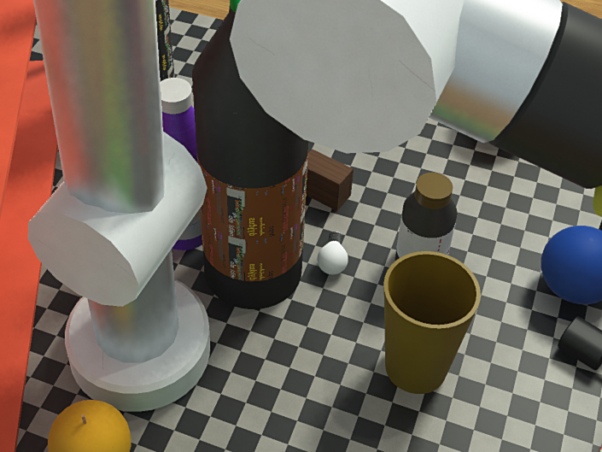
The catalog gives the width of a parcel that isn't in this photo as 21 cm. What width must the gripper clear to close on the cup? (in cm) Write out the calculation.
Distance ≈ 72.6 cm
Edge pixels: (384, 322), (470, 322)
Size in pixels = 470 - 384 = 86 px
Focal length ≈ 980 px
Actual size = distance * size in pixels / focal length = 72.6 * 86 / 980 = 6.4 cm
